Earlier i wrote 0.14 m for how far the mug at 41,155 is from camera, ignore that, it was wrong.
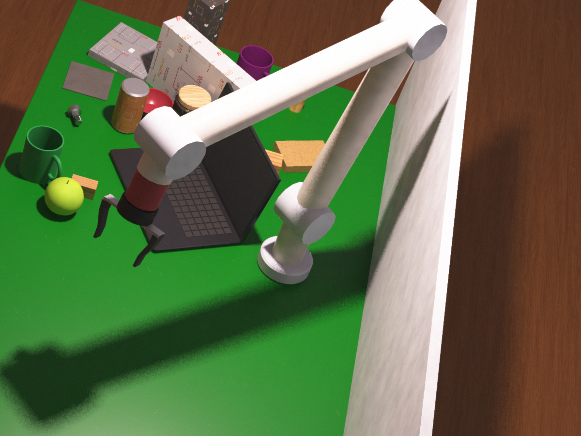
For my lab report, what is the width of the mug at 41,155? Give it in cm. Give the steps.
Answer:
Distance from the camera ≈ 338.2 cm
Edge pixels: (22, 153), (60, 155)
Size in the image = √((60 − 22)² + (155 − 153)²) = 38 px
Focal length ≈ 1550 px
Actual size = distance from the camera × size in the image / focal length = 338.2 × 38 / 1550 = 8.3 cm
